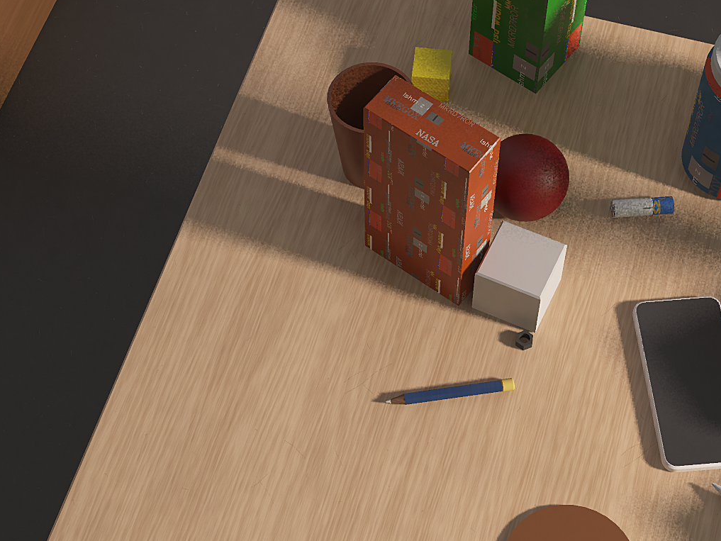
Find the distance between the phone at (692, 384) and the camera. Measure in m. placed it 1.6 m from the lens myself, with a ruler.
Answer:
1.6 m
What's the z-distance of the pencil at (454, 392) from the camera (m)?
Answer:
Roughly 1.6 m
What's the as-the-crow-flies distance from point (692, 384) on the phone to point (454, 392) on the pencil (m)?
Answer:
Roughly 0.2 m
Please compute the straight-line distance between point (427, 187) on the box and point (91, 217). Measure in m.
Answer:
Roughly 1.7 m
